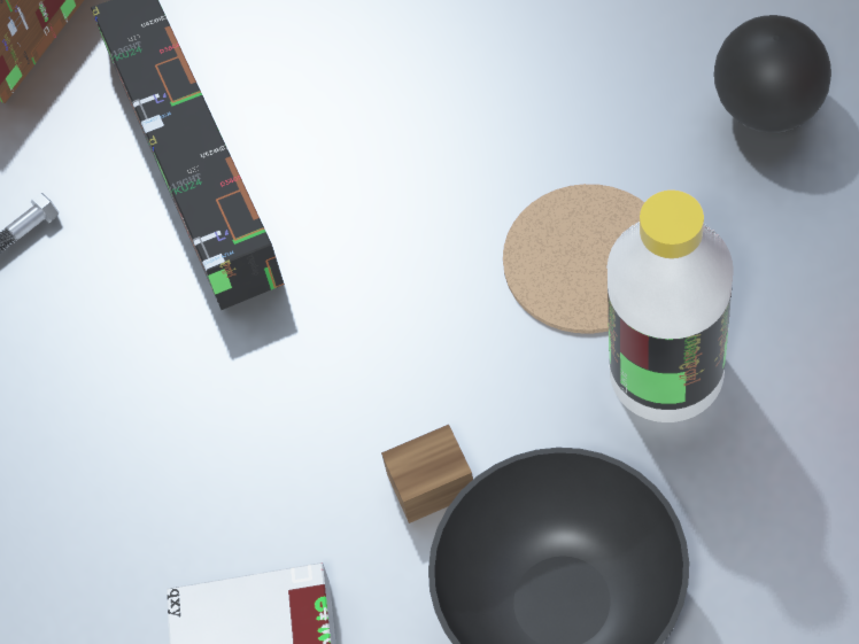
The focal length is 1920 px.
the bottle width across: 0.06 metres.
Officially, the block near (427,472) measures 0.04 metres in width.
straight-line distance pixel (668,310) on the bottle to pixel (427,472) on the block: 0.16 metres.
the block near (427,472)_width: 0.04 metres.
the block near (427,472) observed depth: 1.01 metres.
